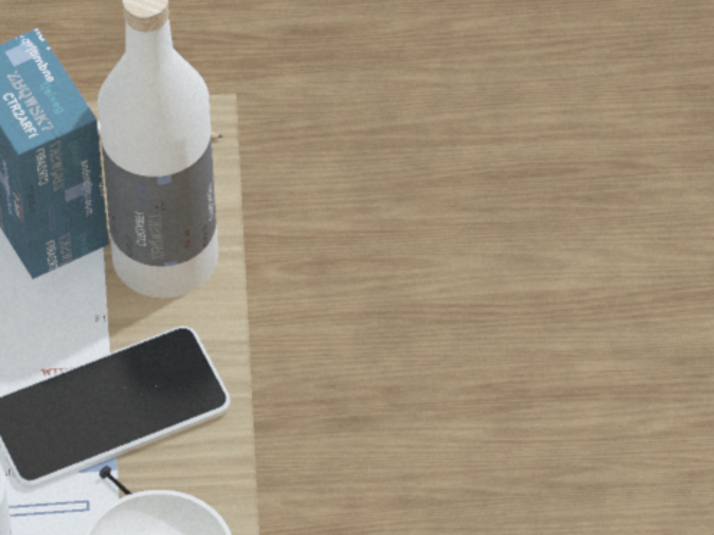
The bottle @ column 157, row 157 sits 3.38 m from the camera.
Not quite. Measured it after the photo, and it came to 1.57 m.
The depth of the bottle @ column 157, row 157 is 1.57 m.
